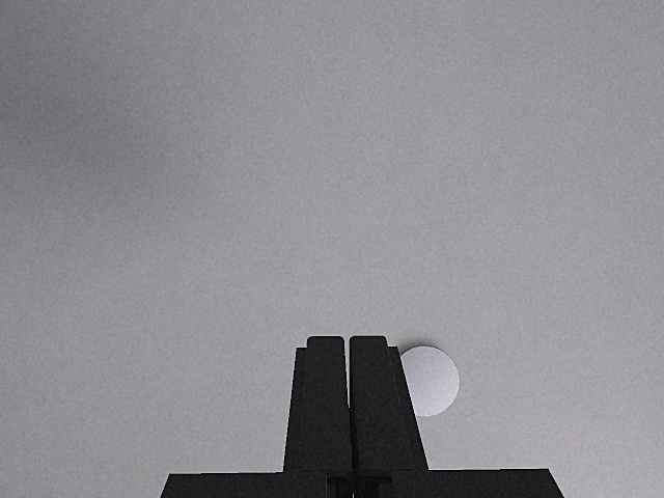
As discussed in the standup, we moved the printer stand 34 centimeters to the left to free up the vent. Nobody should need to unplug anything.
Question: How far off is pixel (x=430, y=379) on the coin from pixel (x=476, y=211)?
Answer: Between pixel (x=430, y=379) on the coin and pixel (x=476, y=211), the distance is 5.6 centimeters.

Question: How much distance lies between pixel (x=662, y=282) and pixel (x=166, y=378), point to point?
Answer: From pixel (x=662, y=282) to pixel (x=166, y=378) it is 16.3 centimeters.

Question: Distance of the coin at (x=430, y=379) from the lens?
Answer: The distance between the lens and the coin at (x=430, y=379) is 15.4 centimeters.

